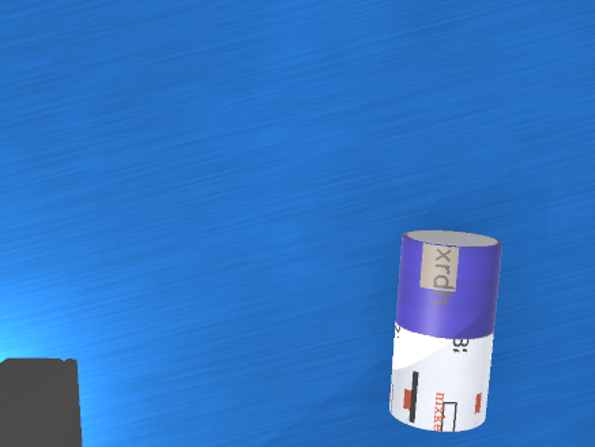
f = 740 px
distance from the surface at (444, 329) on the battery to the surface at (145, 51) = 135 millimeters
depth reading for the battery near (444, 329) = 229 millimeters
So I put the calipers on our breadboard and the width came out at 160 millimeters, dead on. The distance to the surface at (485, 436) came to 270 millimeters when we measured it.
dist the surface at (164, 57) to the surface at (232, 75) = 23 millimeters
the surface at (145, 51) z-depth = 261 millimeters
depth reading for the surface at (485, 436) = 270 millimeters
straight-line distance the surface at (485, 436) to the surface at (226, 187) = 132 millimeters
